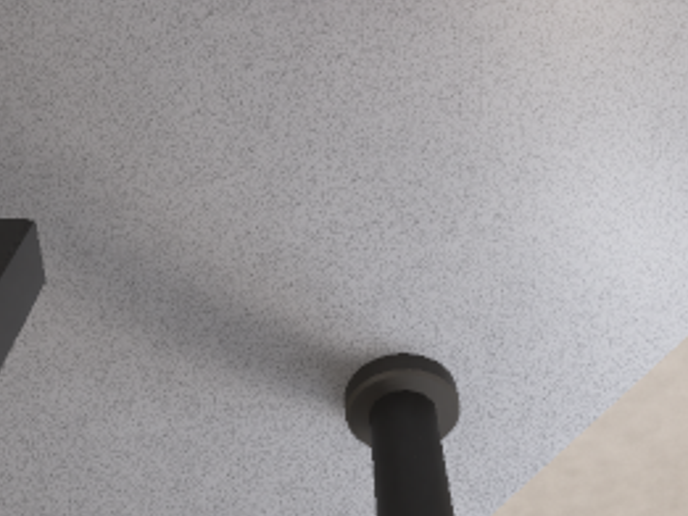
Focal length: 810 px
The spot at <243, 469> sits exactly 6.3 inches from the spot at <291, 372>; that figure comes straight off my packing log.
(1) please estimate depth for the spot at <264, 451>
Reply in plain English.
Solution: In camera coordinates, the spot at <264, 451> has a depth of 38 inches.
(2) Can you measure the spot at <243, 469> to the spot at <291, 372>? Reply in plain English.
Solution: Measured in 3D, the distance from the spot at <243, 469> to the spot at <291, 372> is 6.3 inches.
